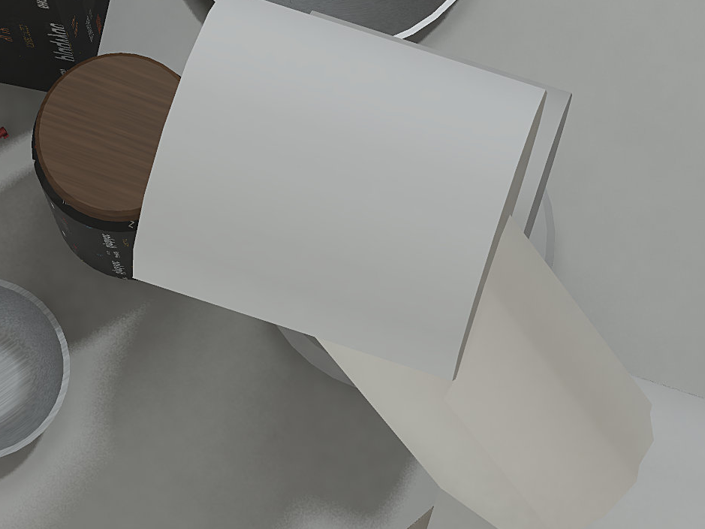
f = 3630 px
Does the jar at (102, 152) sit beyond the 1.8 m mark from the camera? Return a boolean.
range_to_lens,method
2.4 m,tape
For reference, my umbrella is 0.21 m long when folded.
True
